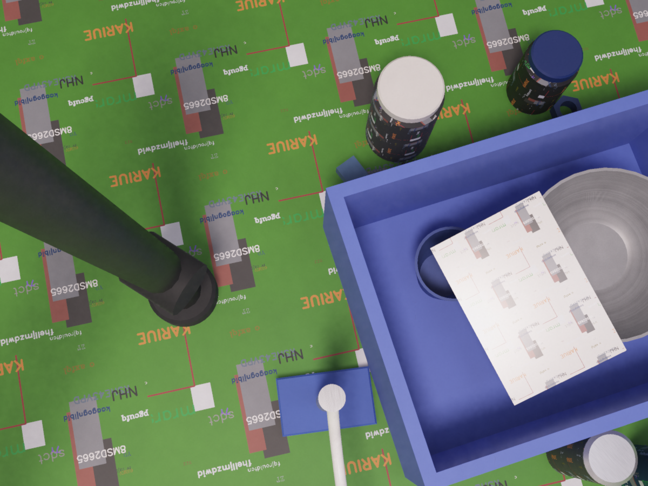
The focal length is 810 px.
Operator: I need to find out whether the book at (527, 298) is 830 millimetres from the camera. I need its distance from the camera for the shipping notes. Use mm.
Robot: 799 millimetres.
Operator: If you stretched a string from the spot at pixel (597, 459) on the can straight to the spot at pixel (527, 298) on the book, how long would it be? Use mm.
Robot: 166 millimetres.
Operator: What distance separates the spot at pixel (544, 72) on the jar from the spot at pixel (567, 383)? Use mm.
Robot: 351 millimetres.
